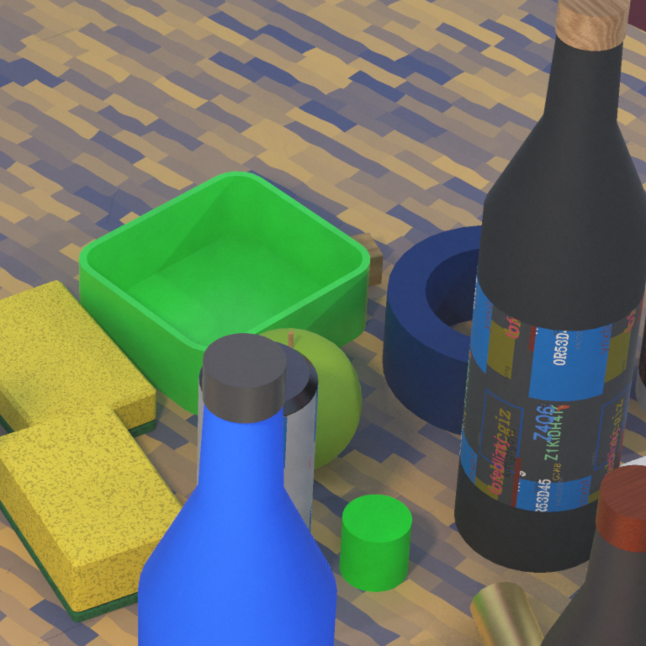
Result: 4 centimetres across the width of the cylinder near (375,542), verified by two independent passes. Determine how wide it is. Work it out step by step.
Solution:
Actual size ≈ 4.0 cm (from the question)
There's nothing to calculate: the width is 4.0 cm.
